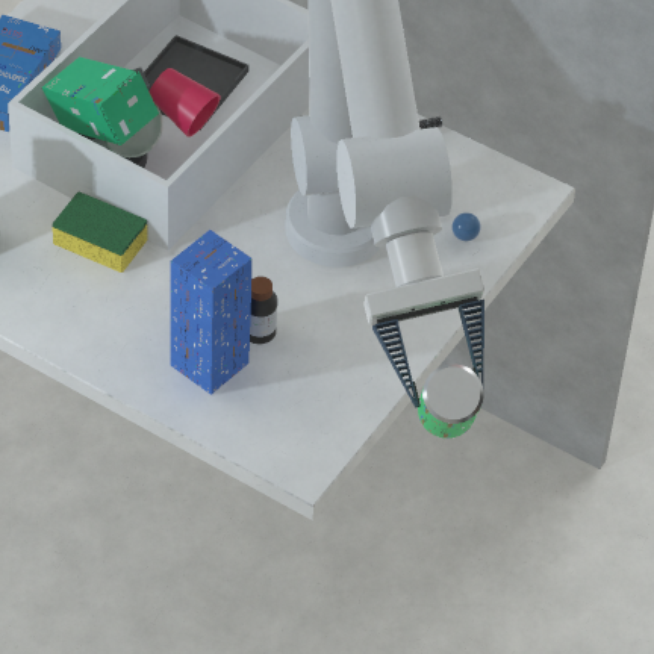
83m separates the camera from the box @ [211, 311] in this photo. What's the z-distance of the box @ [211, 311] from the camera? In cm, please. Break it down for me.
83m can't be right, so I'll go by the picture.
Actual size ≈ 9.7 cm
Edges: (171, 312), (250, 312)
Size in pixels = 250 - 171 = 79 px
Focal length ≈ 2760 px
Depth = focal length × actual size / size in pixels = 2760 × 9.7 / 79 = 338.9 cm
